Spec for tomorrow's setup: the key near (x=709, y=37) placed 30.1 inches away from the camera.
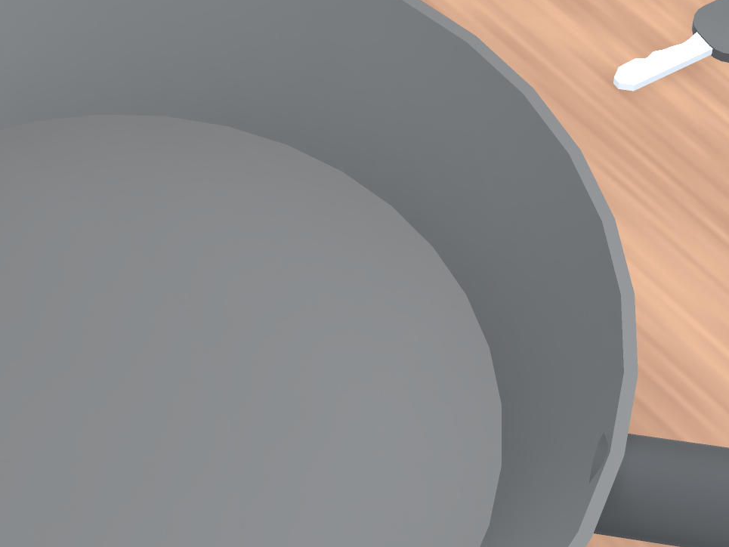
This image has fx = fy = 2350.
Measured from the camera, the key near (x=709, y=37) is 24 inches away.
